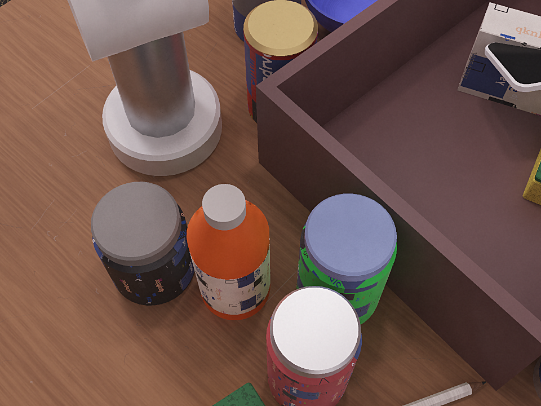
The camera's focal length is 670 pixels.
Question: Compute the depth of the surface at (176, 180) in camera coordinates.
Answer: 654 mm

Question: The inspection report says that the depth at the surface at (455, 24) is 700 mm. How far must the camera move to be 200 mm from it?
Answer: 500 mm

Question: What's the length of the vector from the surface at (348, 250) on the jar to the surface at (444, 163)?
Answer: 209 mm

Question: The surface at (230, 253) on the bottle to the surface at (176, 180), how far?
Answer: 182 mm

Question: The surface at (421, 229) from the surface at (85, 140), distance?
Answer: 340 mm

